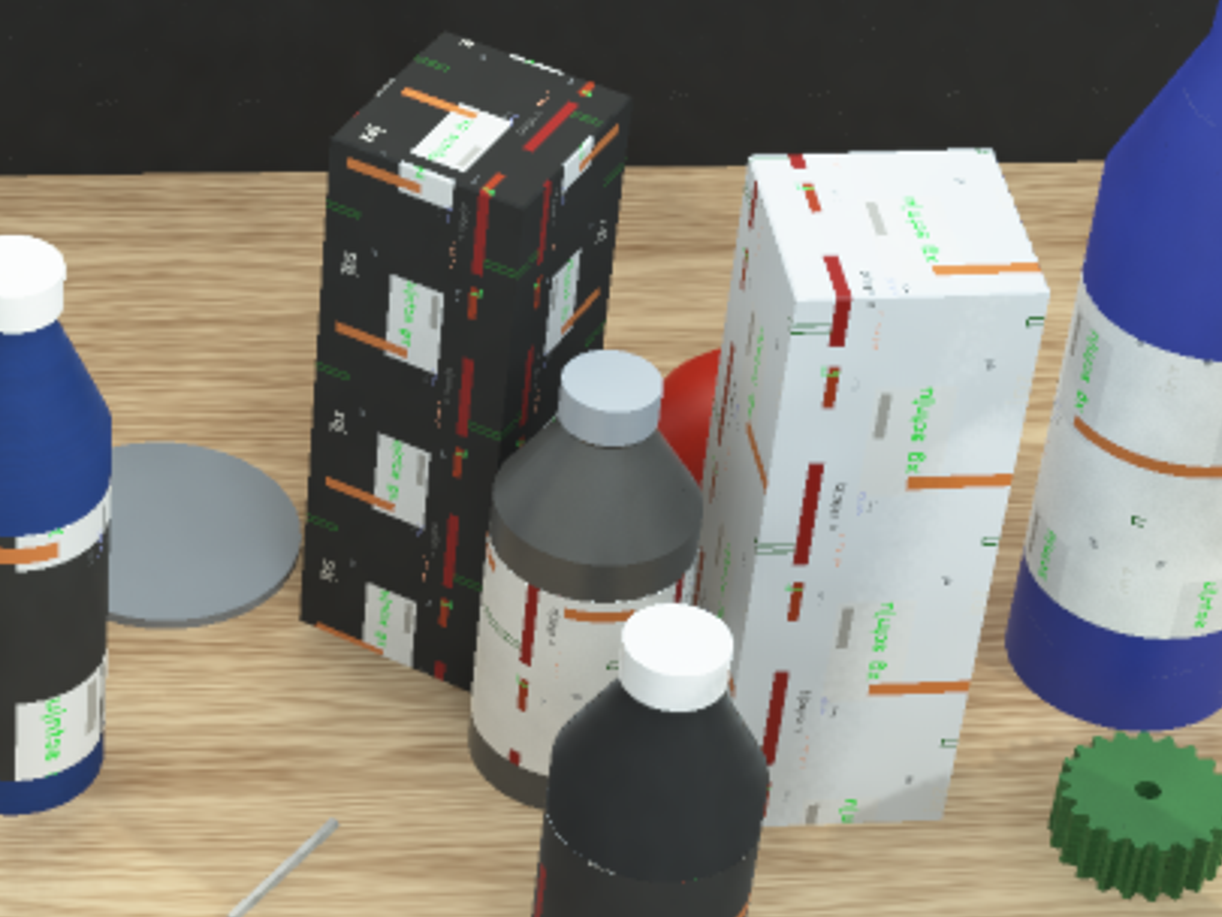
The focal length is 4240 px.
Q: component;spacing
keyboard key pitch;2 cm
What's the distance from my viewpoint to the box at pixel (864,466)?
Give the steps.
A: True span ≈ 9.5 cm
Endpoints: (708, 462), (1006, 505)
Span in pixels = √((1006 - 708)² + (505 - 462)²) = 301 px
Depth = focal length × true span / span in pixels = 4240 × 9.5 / 301 = 133.8 cm
